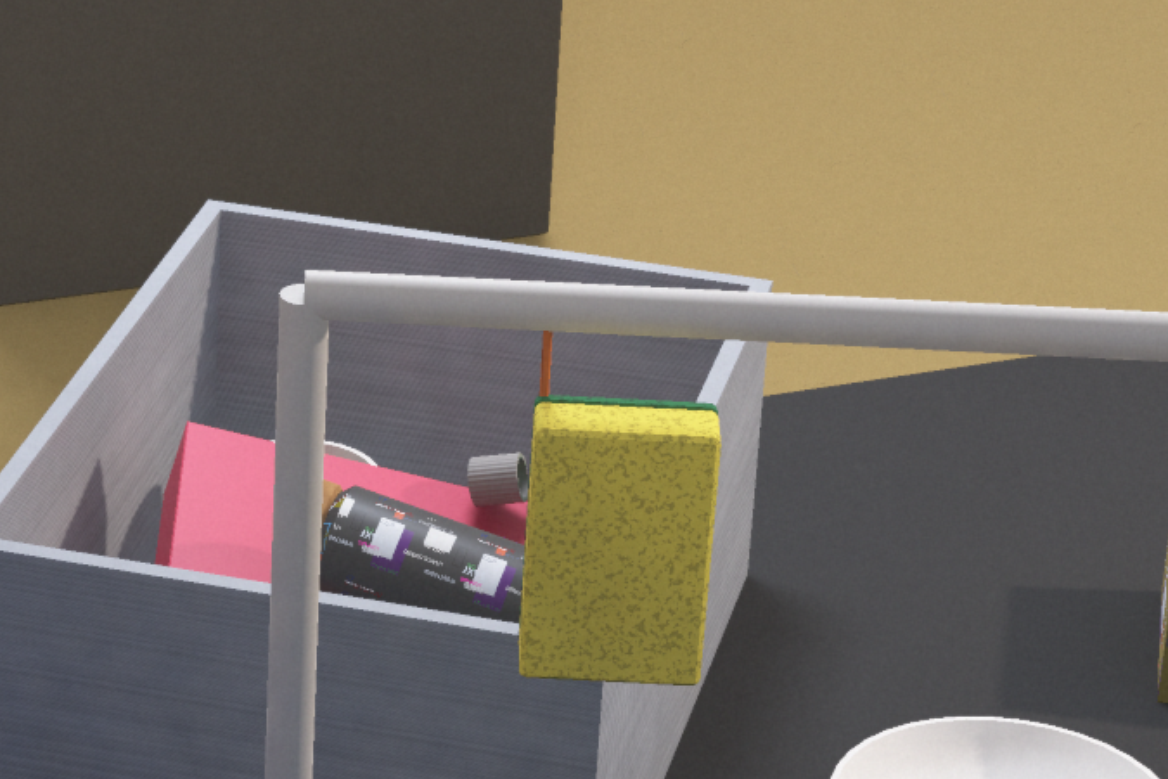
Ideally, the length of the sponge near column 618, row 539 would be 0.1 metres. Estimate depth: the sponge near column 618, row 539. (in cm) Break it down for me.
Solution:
True span: about 11.5 cm
Edges: (610, 681), (629, 398)
Span in pixels = sqrt((629 - 610)^2 + (681 - 398)^2) = 284 px
Focal length: about 4450 px
Distance from the camera = focal length * true span / span in pixels = 4450 * 11.5 / 284 = 180.2 cm
